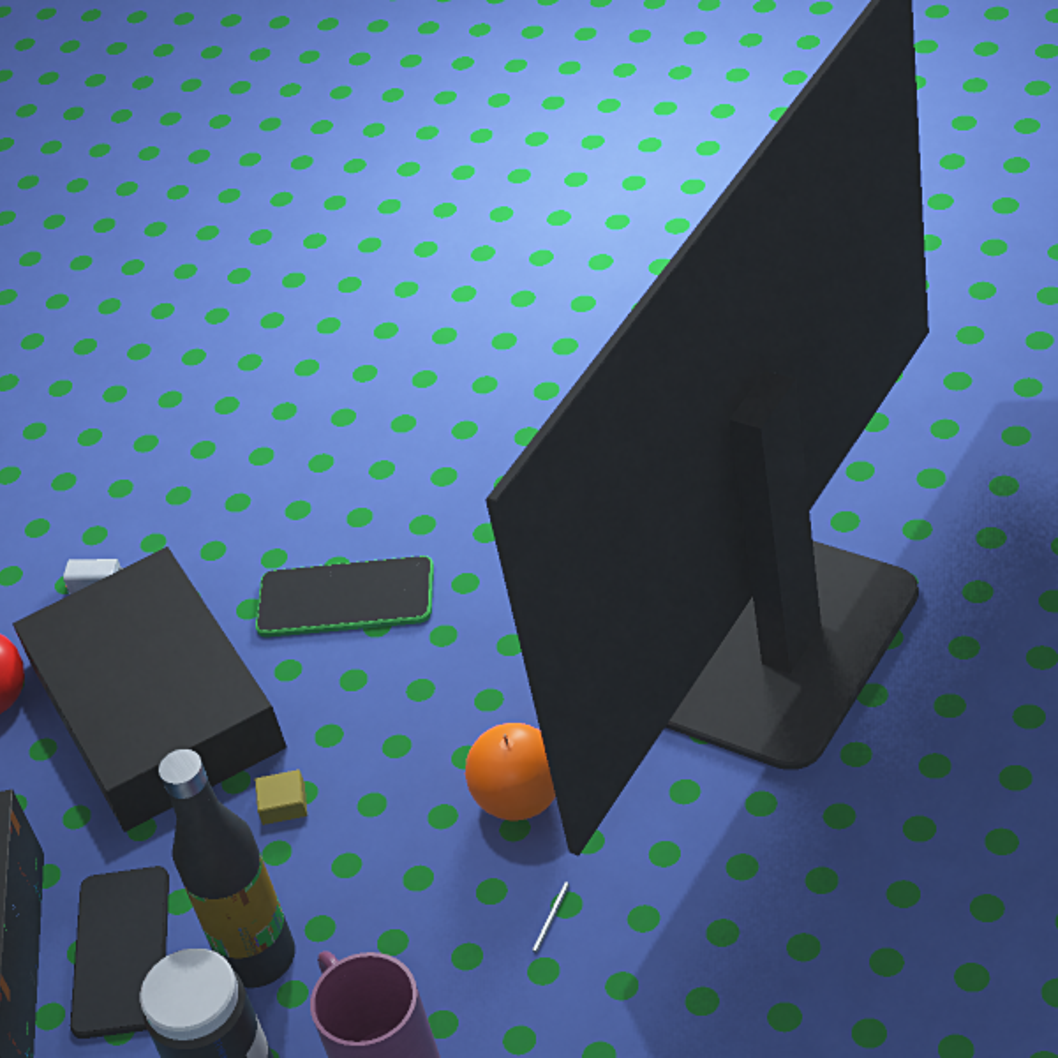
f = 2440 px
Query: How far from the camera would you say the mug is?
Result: 6 ft
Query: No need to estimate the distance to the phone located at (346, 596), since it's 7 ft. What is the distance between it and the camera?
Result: 7 ft
